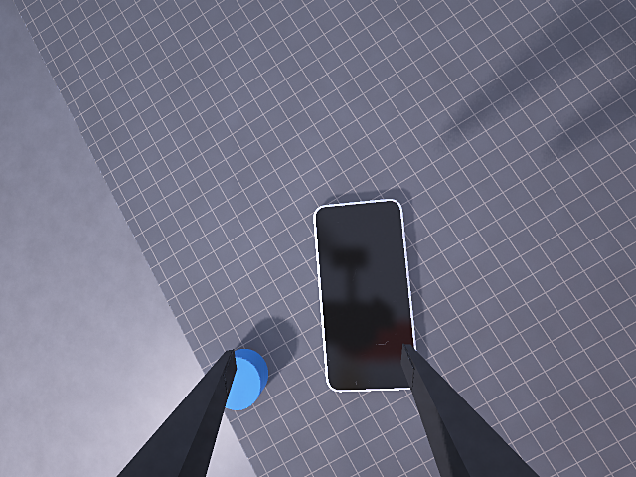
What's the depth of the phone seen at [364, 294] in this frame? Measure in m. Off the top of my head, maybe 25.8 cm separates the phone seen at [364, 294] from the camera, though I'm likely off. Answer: The z-distance from the camera to the phone seen at [364, 294] is 0.233 meters.
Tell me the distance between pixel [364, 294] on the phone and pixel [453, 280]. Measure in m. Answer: A string stretched from pixel [364, 294] on the phone to pixel [453, 280] would measure 0.073 meters.
